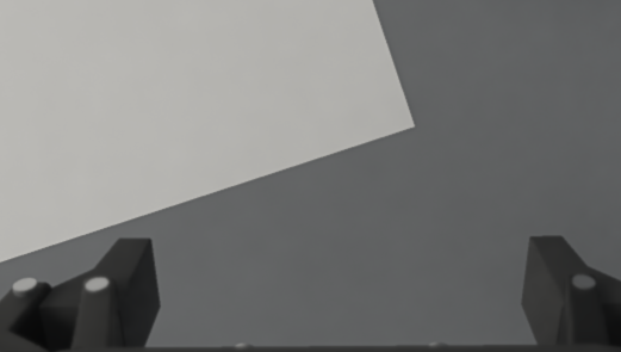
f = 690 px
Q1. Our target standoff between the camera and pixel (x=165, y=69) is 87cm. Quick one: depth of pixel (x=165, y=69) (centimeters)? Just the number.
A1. 31.3

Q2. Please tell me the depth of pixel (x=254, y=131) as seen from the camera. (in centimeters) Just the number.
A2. 32.6

